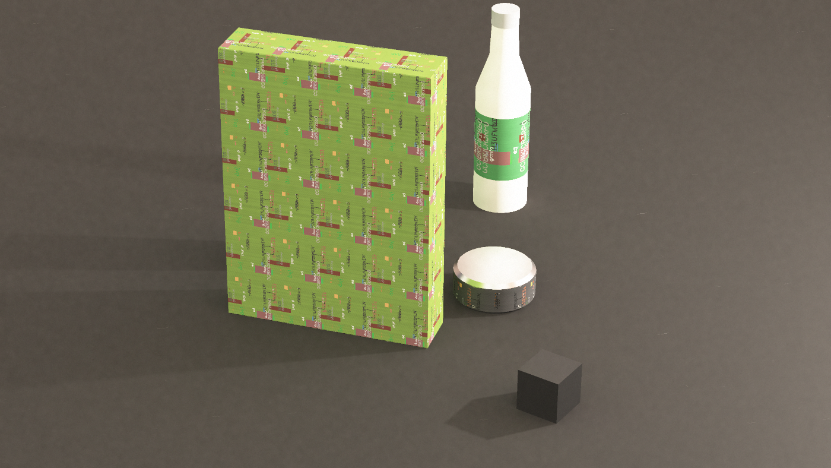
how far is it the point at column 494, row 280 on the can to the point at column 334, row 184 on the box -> Close to 0.21 meters.
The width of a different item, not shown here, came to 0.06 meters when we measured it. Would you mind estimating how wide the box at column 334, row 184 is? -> 0.22 meters
